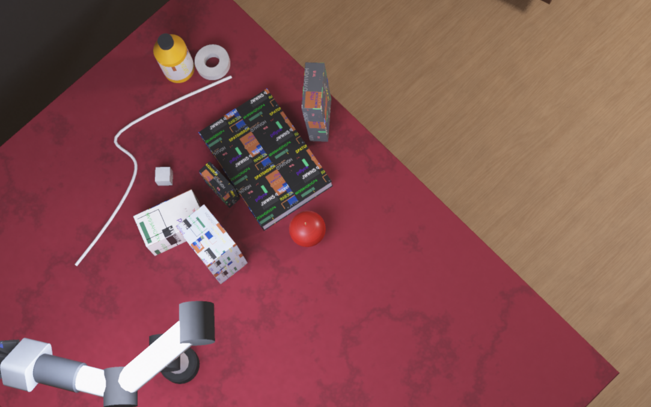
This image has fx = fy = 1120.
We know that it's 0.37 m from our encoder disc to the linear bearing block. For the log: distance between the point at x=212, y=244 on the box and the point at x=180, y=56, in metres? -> They're about 0.41 m apart.
